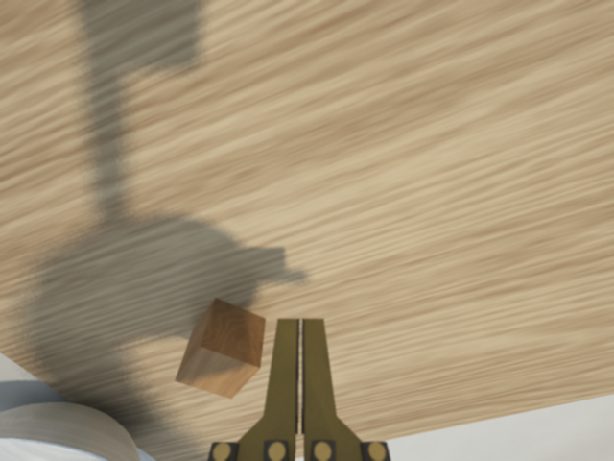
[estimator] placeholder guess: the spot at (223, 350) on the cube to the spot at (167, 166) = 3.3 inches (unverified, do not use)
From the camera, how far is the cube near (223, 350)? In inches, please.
6.7 inches
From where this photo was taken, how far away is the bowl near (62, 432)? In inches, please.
8.2 inches
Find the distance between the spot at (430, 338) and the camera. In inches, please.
8.7 inches
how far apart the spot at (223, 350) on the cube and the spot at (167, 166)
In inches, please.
3.9 inches
